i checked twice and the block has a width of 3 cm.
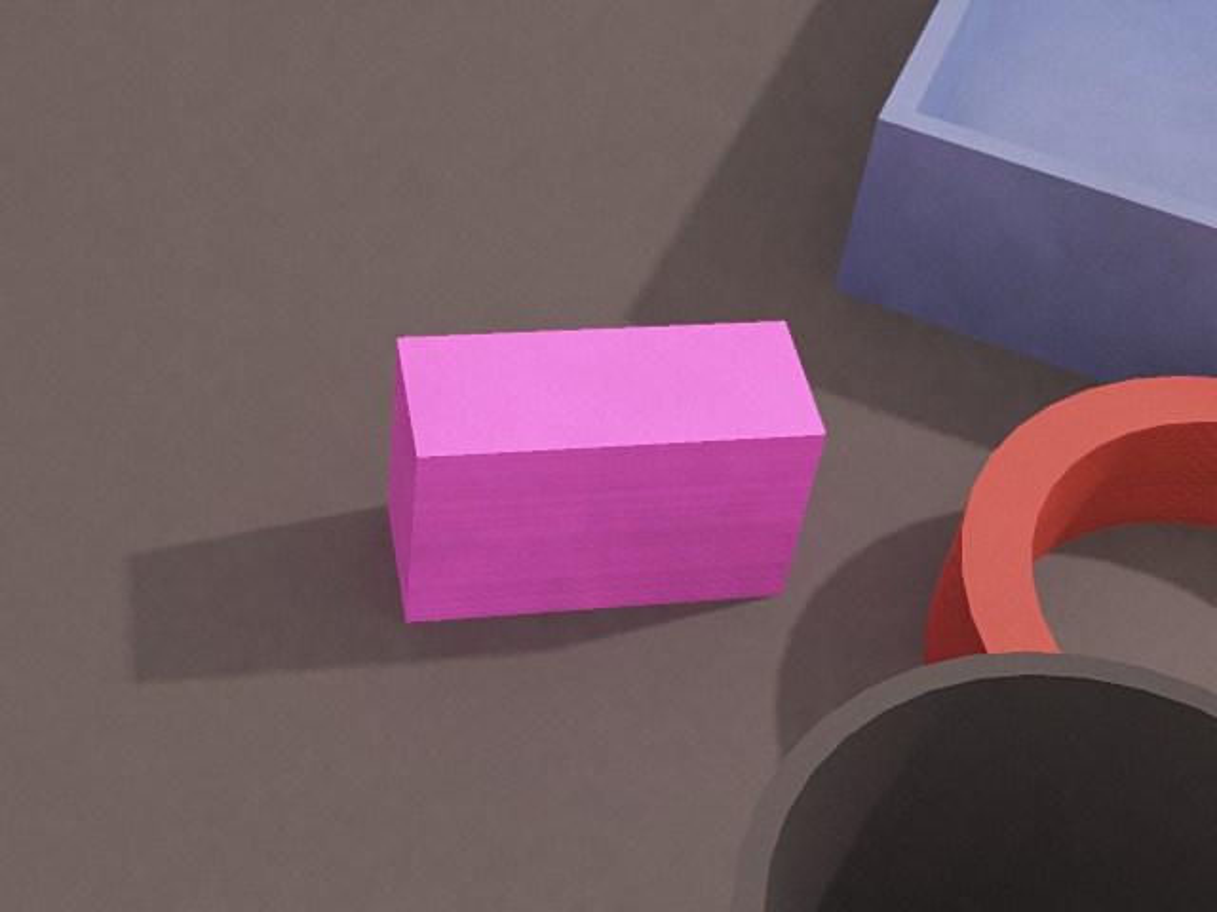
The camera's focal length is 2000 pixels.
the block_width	3 cm
